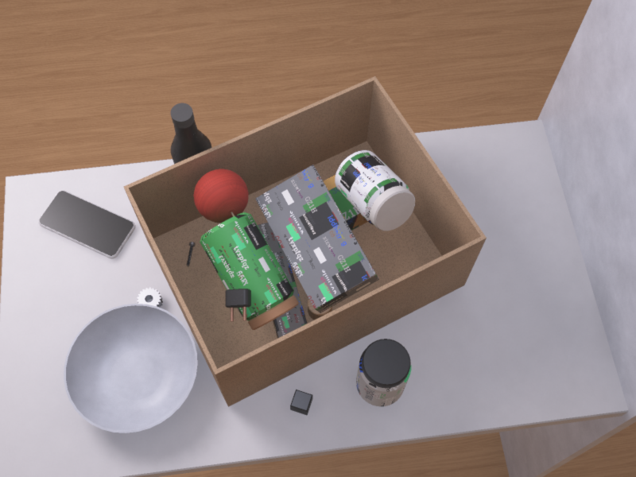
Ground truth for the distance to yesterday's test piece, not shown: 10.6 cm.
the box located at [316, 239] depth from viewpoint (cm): 110.8
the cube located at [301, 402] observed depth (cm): 111
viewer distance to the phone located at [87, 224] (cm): 124.5
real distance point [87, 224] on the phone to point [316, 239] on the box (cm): 38.7
